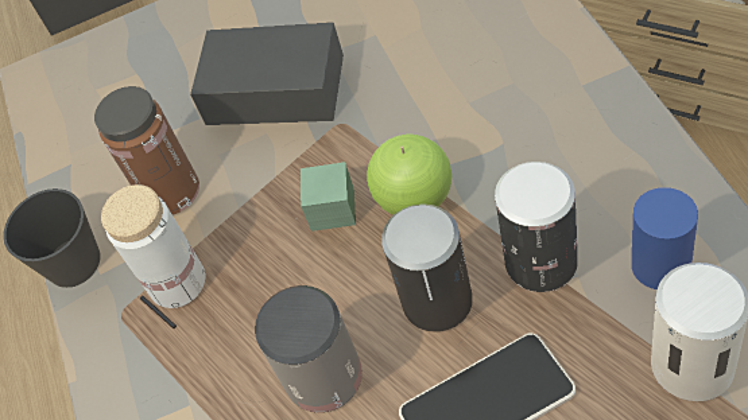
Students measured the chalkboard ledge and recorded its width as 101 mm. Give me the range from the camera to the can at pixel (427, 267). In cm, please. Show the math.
Physical size ≈ 6.2 cm
Edge pixels: (393, 277), (463, 259)
Apparent size = √((463 − 393)² + (277 − 259)²) = 72 px
Focal length ≈ 1030 px
Distance from the camera = focal length × physical size / apparent size = 1030 × 6.2 / 72 = 88.7 cm
